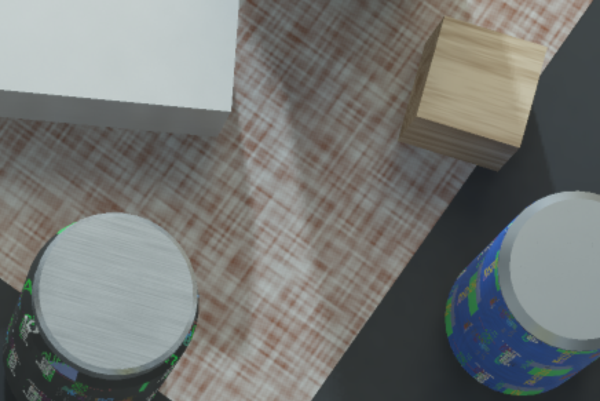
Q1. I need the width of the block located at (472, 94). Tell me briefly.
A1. The block located at (472, 94) has a width of 0.05 meters.

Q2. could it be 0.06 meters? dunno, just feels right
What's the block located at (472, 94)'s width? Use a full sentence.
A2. The span of the block located at (472, 94) from edge to edge is 0.05 meters.

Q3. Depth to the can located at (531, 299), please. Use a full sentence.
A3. Measured from the camera, the can located at (531, 299) is 1.41 meters away.

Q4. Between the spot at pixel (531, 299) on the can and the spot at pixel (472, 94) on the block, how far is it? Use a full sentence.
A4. The spot at pixel (472, 94) on the block and the spot at pixel (531, 299) on the can are 0.13 meters apart.

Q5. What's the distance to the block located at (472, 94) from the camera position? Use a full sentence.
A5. Along the camera's viewing axis, the block located at (472, 94) is 1.5 meters out.

